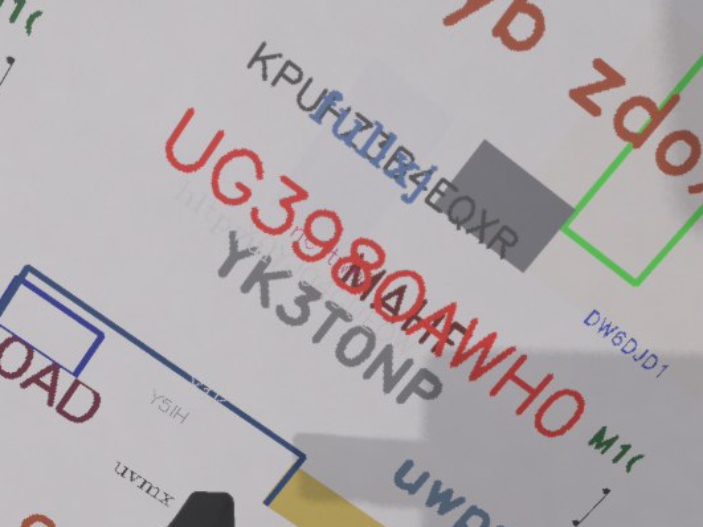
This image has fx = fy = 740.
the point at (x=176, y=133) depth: 11.7cm
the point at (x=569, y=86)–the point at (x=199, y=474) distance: 9cm
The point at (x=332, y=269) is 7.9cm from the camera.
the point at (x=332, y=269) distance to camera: 7.9cm
